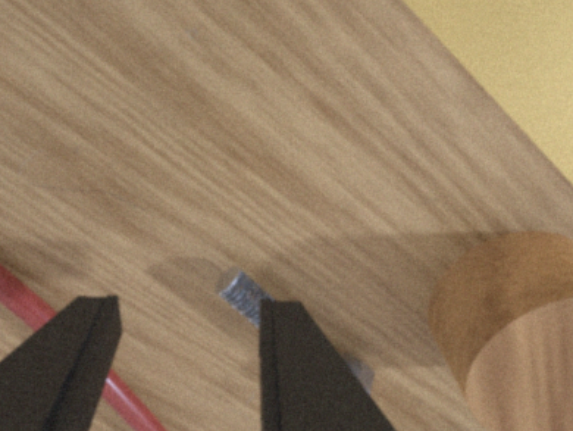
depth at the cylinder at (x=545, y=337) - 4.1 in
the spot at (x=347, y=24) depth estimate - 3.9 in
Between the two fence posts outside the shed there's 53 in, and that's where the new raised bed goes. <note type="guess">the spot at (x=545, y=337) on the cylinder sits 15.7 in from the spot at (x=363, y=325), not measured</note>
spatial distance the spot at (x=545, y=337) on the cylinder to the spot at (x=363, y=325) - 1.6 in
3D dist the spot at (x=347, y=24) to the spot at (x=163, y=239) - 2.3 in
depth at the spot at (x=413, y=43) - 4 in
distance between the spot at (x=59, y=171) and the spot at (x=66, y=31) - 1.1 in
